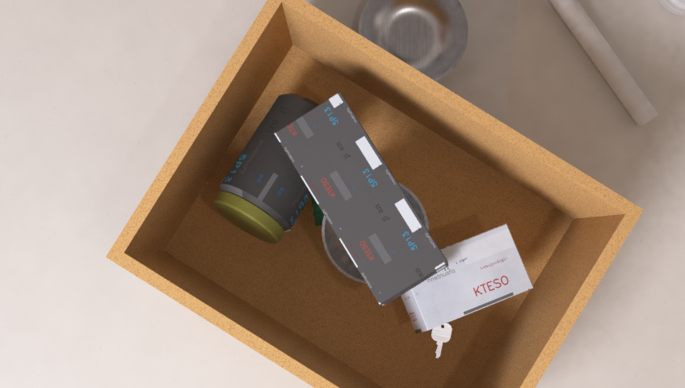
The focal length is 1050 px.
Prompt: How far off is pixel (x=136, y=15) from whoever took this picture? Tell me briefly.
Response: 120.1 cm, roughly.

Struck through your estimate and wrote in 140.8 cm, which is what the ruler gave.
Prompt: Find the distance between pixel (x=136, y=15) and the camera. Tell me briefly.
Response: 140.8 cm from the camera.

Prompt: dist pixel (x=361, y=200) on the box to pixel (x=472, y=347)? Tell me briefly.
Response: Straight line: 33.7 cm.

